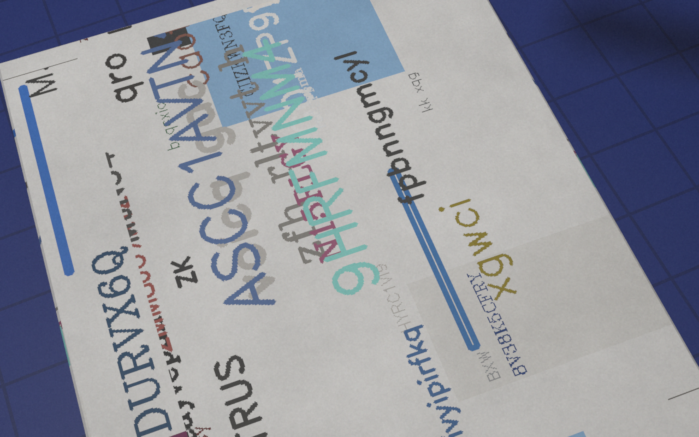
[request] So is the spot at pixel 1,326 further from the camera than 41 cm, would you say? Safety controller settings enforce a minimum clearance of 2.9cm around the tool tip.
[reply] no
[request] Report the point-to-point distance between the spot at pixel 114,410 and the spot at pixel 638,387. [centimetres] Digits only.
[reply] 14.1
